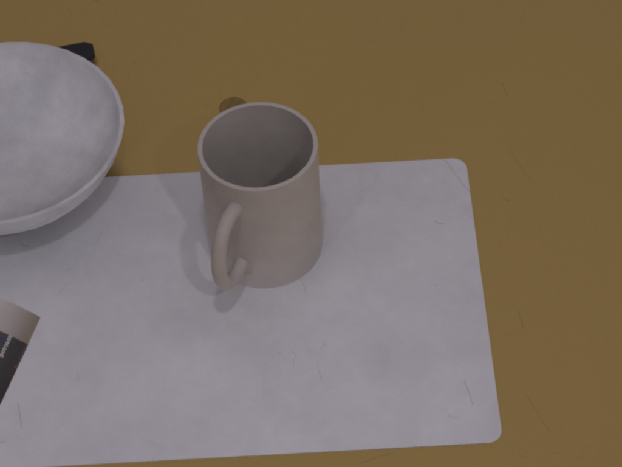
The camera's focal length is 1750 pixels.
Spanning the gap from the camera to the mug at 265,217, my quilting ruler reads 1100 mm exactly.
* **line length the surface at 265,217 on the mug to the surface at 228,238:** 31 mm
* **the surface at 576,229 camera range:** 1180 mm
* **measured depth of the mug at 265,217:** 1100 mm
